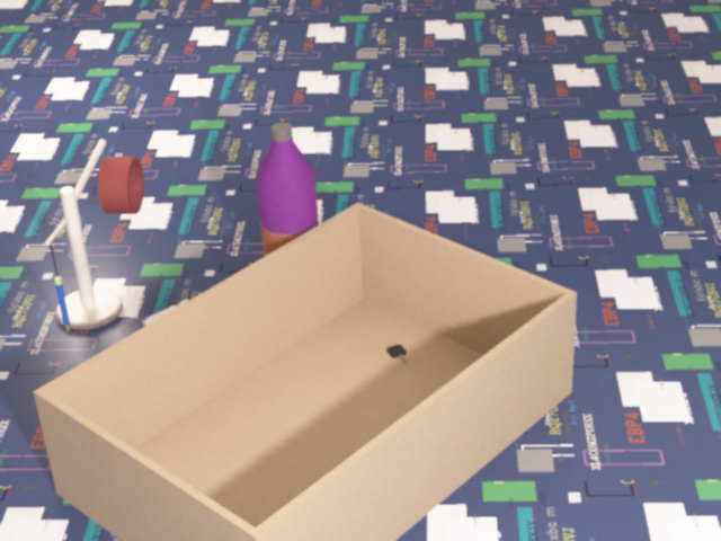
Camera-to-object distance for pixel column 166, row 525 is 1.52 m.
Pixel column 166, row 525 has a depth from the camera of 1.52 m.
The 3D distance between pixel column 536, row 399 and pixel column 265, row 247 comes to 0.49 m.
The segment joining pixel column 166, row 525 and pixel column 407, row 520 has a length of 0.3 m.
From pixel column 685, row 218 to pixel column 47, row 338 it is 1.08 m.
